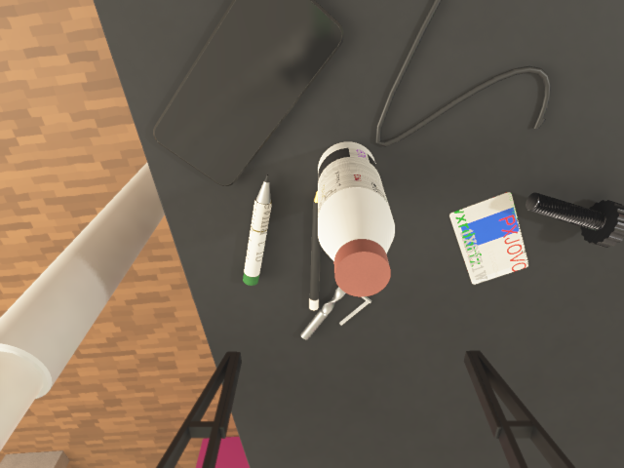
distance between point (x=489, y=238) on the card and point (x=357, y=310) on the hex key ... 0.144 metres.
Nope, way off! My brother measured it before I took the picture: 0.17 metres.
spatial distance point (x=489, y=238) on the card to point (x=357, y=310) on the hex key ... 0.17 metres.
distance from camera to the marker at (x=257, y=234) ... 0.44 metres.
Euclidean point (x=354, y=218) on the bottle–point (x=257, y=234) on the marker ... 0.173 metres.
